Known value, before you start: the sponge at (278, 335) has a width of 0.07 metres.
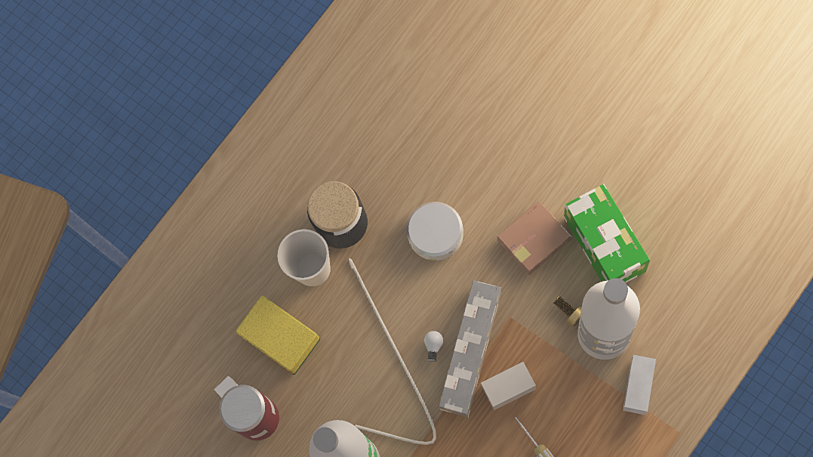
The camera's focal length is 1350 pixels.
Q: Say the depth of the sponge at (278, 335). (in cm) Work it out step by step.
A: True size ≈ 7.0 cm (as stated)
Opposite edges: (264, 354), (291, 316)
Size in the image = √((291 − 264)² + (354 − 316)²) = 47 px
Distance = focal length × true size / size in the image = 1350 × 7.0 / 47 = 201.1 cm
